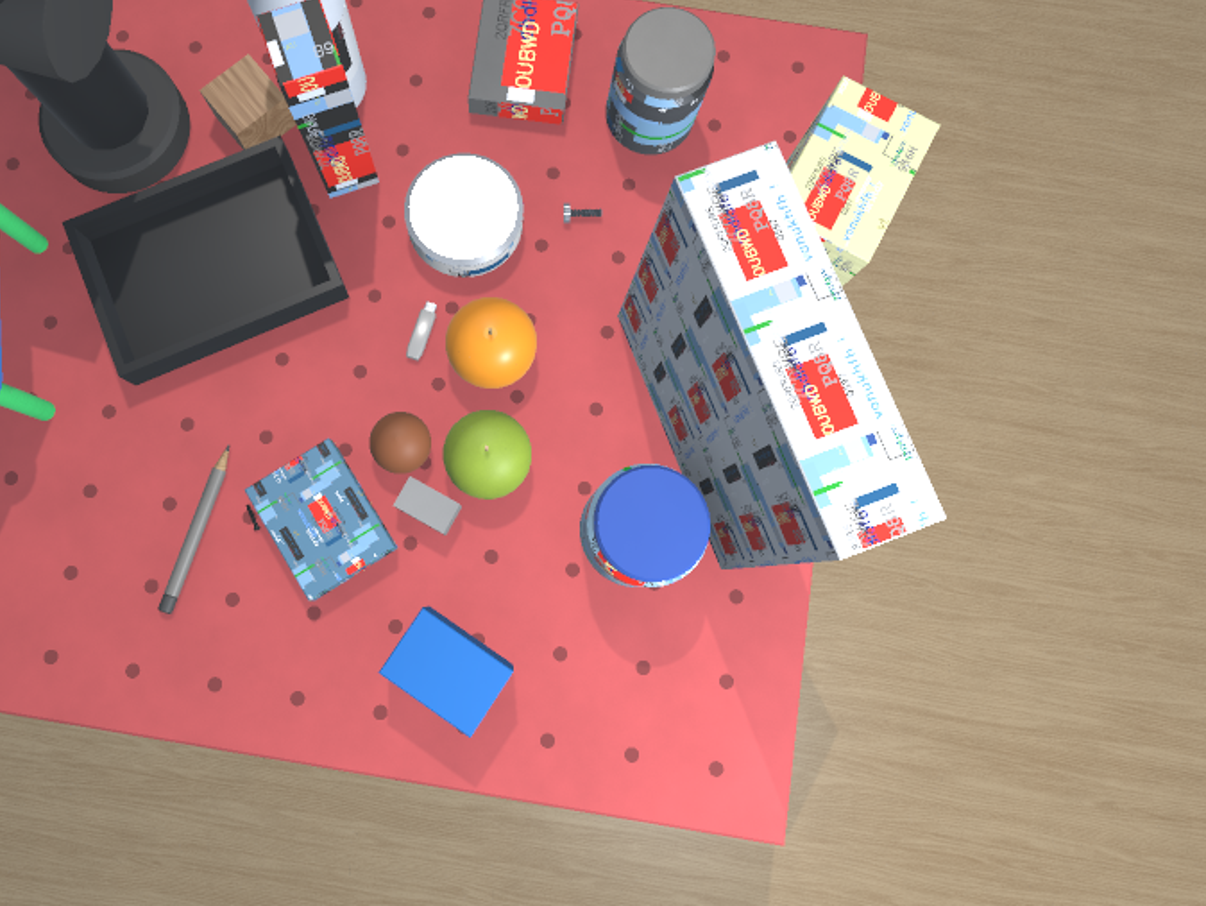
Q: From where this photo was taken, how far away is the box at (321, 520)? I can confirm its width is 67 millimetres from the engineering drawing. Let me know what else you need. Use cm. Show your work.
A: Physical span ≈ 6.7 cm (as stated)
Opposite edges: (277, 545), (363, 494)
Span in pixels = √((363 - 277)² + (545 - 494)²) = 100 px
Focal length ≈ 1080 px
Depth = focal length · physical span / span in pixels = 1080 · 6.7 / 100 = 72.4 cm
